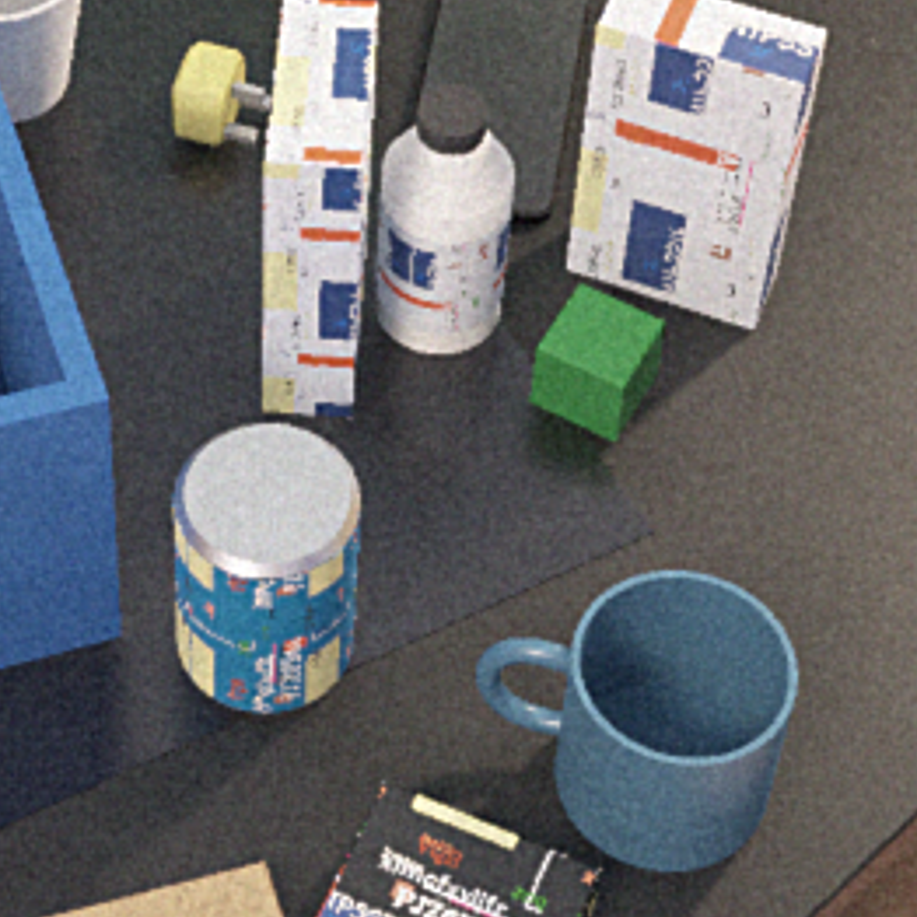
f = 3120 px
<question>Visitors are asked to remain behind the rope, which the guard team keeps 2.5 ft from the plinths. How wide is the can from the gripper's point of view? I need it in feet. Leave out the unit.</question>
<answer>0.2</answer>
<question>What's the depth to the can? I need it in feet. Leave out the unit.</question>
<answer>4</answer>
